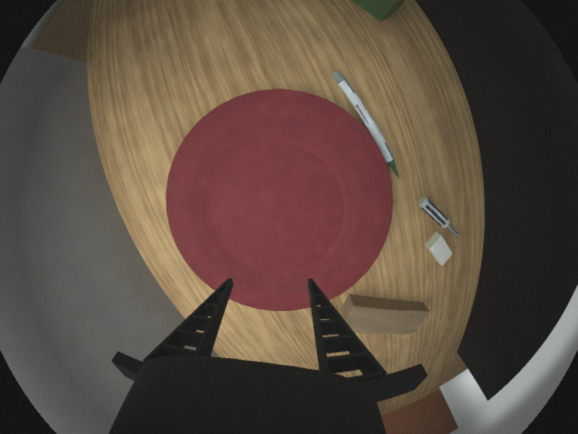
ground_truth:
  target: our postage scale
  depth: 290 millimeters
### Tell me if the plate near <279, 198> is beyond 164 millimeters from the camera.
Yes

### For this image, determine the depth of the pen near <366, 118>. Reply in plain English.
180 millimeters, roughly.

